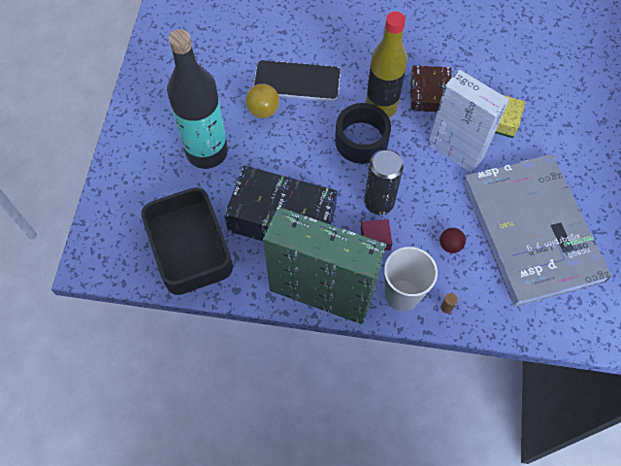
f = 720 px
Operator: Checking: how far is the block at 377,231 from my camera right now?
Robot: around 117.9 centimeters
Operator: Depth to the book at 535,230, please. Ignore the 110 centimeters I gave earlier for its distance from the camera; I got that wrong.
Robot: around 118.3 centimeters
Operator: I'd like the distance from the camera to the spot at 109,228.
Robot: around 121 centimeters
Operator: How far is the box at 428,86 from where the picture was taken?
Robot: around 130.1 centimeters
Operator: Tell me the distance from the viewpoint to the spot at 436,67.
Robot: around 132 centimeters
